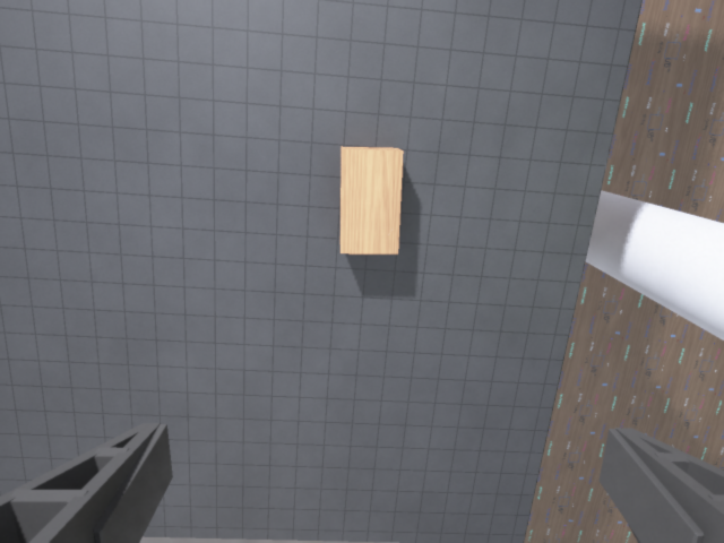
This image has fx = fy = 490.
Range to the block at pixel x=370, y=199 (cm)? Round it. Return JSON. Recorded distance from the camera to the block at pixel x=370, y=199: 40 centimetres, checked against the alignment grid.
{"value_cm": 40}
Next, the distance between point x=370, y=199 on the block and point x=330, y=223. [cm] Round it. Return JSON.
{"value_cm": 6}
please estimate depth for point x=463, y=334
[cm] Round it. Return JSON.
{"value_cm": 48}
